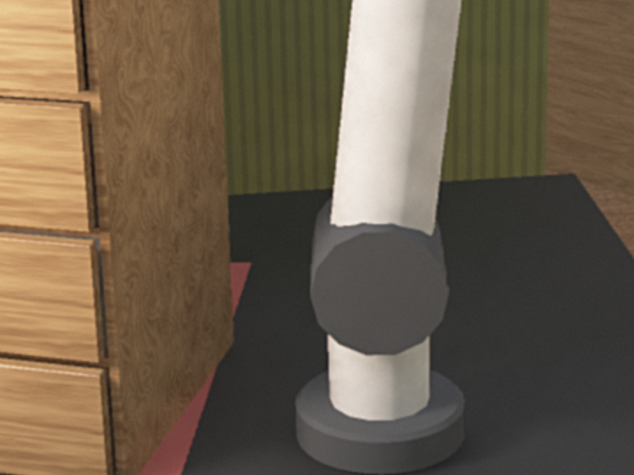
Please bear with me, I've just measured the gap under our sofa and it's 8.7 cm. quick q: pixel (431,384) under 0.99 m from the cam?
no

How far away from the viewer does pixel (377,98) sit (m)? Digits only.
1.32

